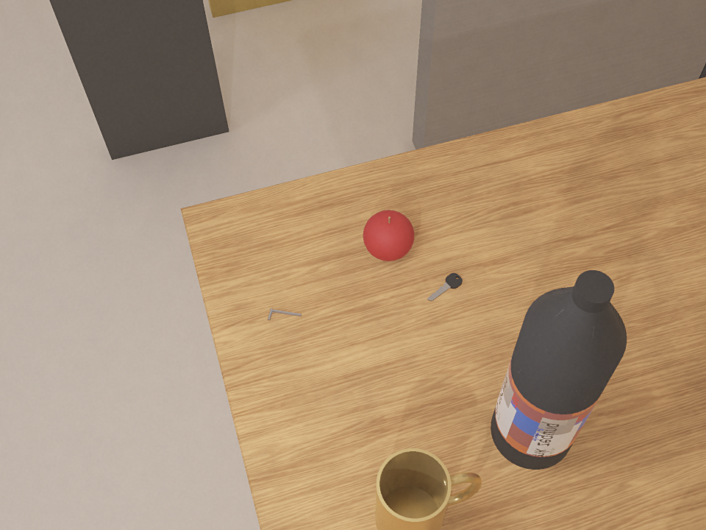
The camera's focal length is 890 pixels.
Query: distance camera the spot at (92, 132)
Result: approx. 2.396m
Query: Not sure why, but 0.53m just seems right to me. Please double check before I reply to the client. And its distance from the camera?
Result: approx. 2.396m
